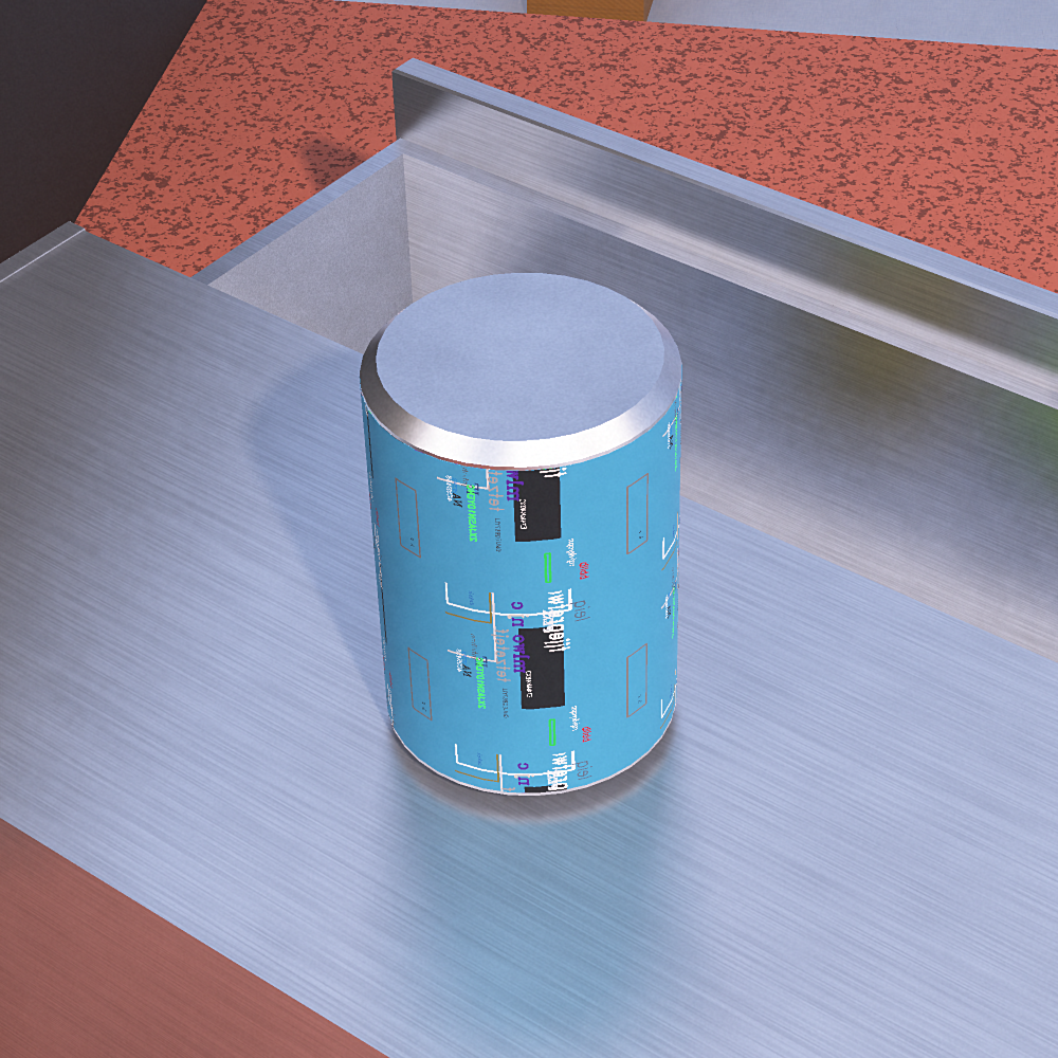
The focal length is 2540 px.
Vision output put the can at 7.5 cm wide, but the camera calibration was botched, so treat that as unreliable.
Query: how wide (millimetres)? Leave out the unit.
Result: 72
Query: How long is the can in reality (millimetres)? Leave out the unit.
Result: 126
